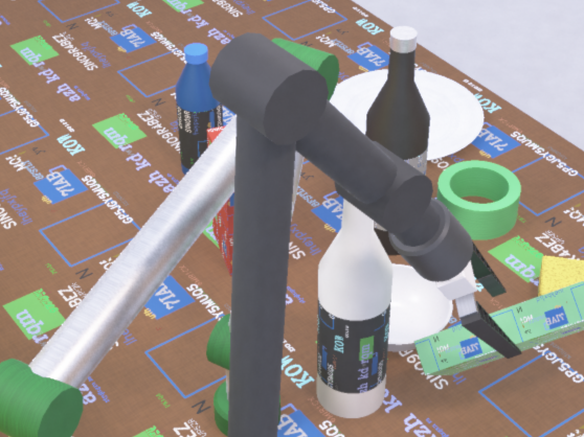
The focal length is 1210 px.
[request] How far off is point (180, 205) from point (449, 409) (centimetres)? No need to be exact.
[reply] 46 cm
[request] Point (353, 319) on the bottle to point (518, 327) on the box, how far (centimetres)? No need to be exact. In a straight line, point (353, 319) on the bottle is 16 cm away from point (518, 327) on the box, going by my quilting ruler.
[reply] 16 cm
